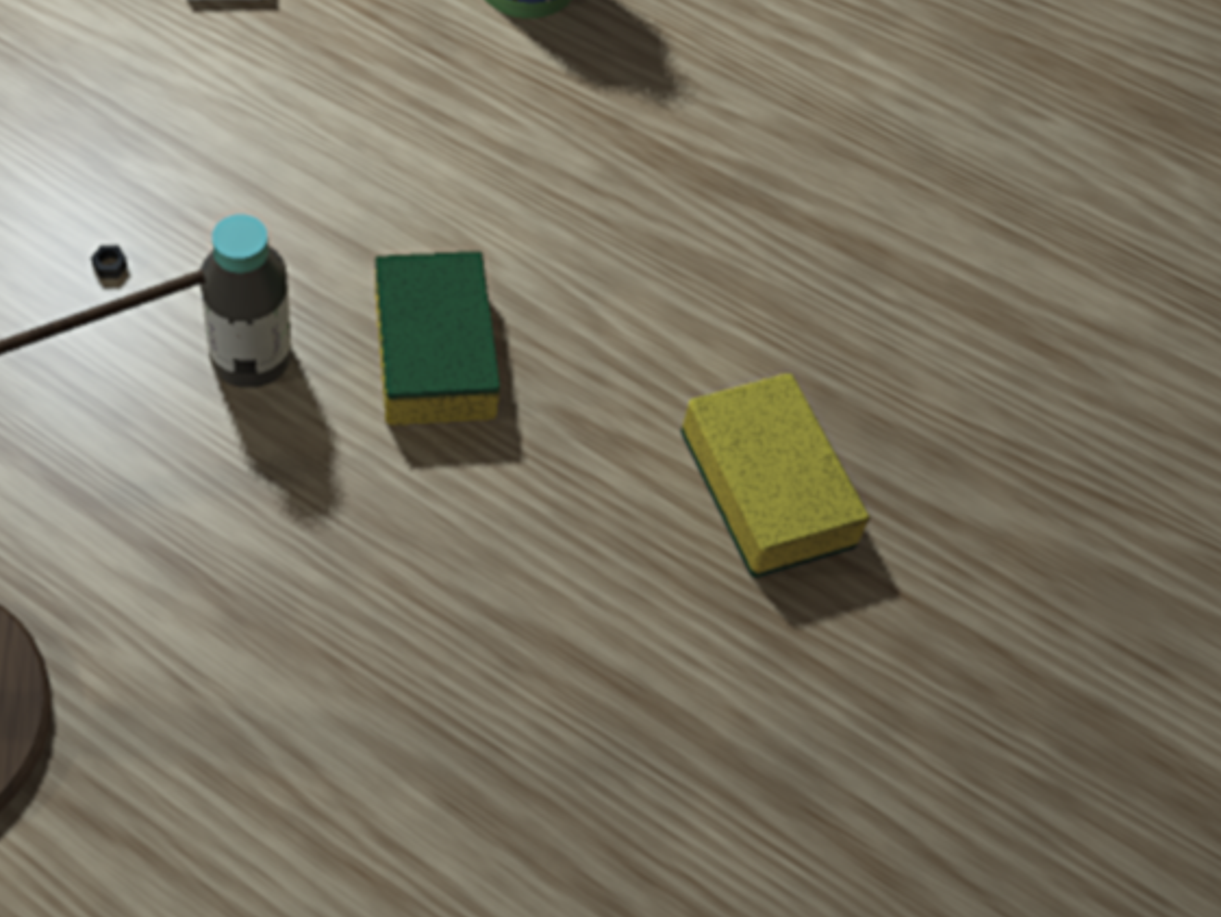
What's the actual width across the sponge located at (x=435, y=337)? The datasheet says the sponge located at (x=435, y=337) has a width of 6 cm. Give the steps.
Actual size ≈ 6.0 cm (as stated)
There's nothing to calculate: the width is 6.0 cm.
